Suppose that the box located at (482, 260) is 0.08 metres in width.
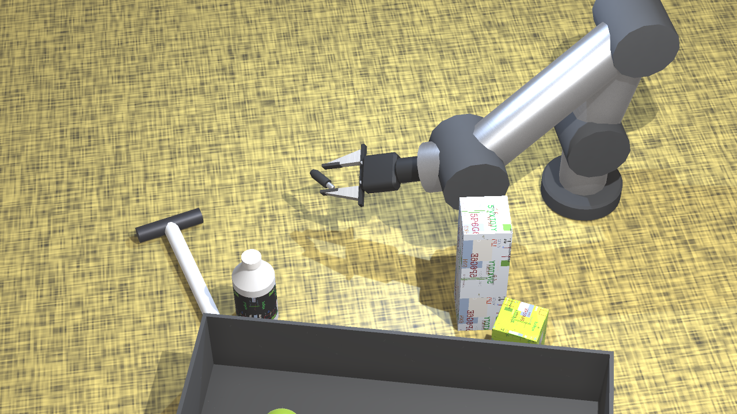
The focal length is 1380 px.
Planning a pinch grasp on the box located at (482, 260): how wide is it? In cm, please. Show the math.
Real span ≈ 8.0 cm, as given
There's nothing to calculate: the width is 8.0 cm.
